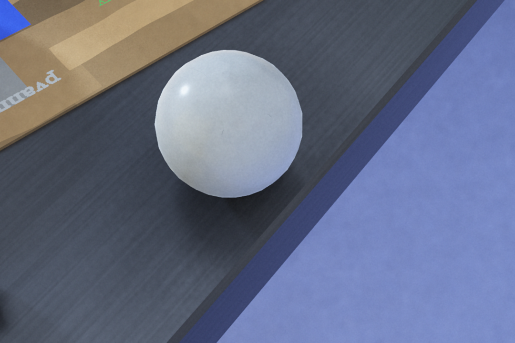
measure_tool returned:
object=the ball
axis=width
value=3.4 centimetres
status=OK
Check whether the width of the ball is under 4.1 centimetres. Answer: yes
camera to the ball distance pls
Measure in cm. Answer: 18.1 centimetres
